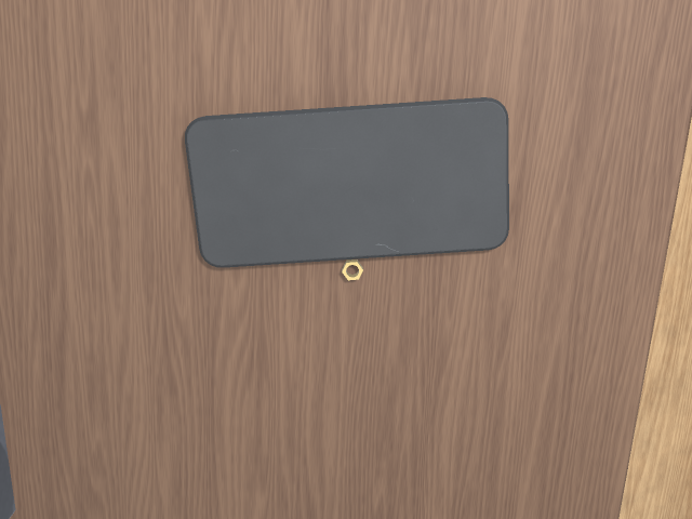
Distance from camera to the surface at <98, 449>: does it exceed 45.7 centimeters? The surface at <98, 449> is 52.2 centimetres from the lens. yes
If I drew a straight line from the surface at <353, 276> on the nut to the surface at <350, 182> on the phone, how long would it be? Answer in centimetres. 6.7 centimeters
